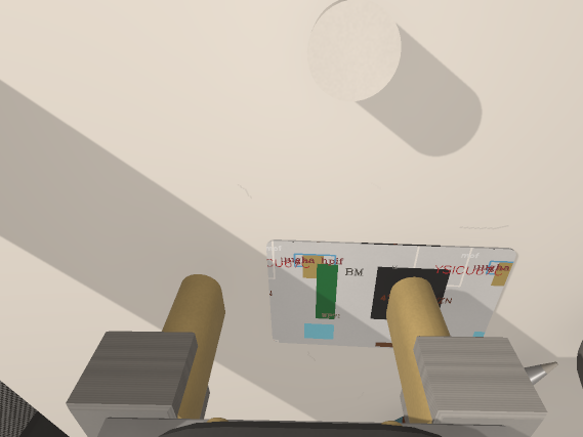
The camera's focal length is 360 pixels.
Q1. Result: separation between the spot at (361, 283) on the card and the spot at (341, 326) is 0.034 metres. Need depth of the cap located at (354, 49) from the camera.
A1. 0.11 metres.

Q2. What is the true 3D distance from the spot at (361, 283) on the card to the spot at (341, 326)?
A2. 0.034 metres.

